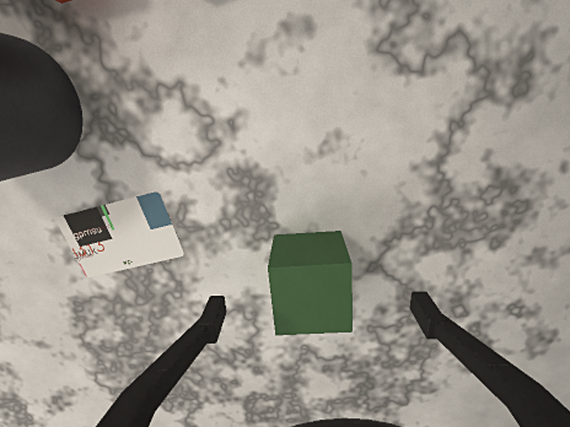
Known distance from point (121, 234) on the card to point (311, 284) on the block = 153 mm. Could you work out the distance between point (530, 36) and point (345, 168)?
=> 133 mm
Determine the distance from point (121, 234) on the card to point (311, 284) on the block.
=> 153 mm
